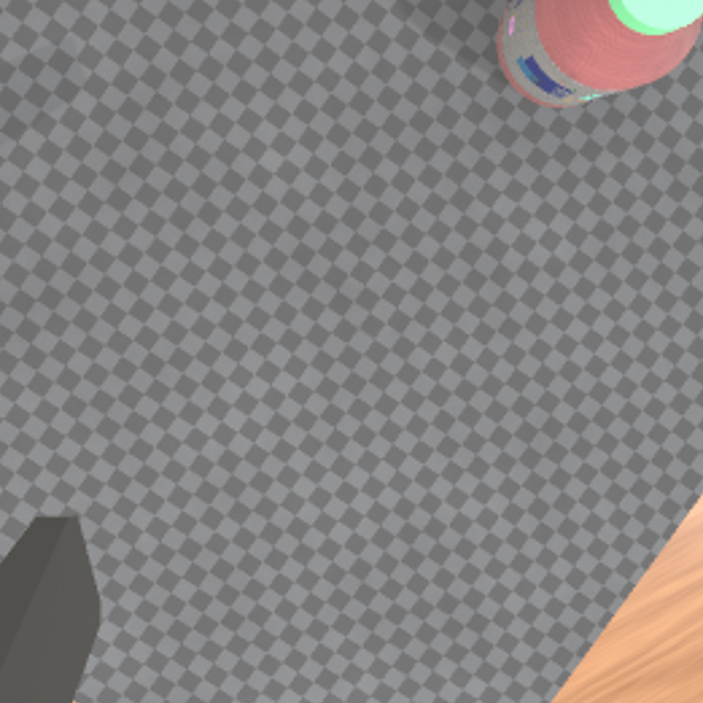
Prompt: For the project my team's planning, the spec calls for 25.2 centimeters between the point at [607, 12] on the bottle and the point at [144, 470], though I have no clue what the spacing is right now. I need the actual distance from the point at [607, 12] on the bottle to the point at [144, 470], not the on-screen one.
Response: Close to 28.6 centimeters.

